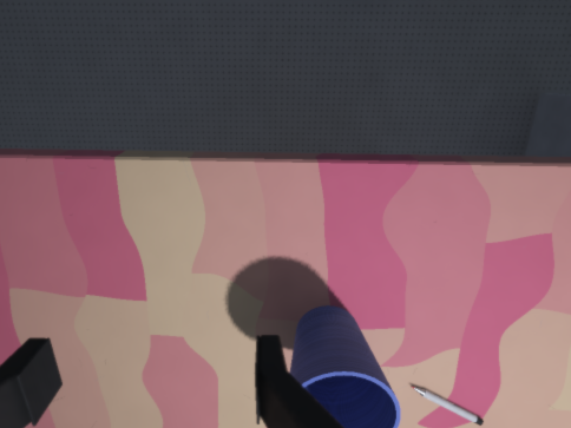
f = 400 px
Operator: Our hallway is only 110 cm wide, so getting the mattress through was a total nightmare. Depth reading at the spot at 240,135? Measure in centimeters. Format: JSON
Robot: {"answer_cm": 117.2}
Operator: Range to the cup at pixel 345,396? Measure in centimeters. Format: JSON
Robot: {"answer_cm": 32.8}
